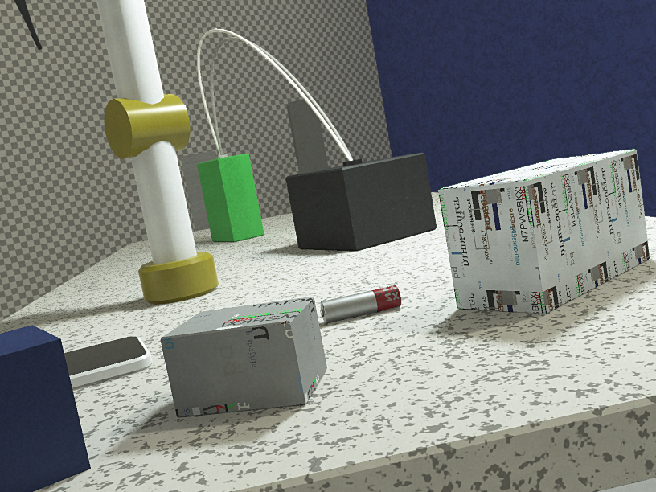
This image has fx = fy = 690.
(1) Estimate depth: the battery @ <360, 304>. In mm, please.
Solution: 429 mm
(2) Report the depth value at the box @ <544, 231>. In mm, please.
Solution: 364 mm
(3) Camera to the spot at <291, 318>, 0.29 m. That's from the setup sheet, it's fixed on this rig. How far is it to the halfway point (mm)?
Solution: 145 mm
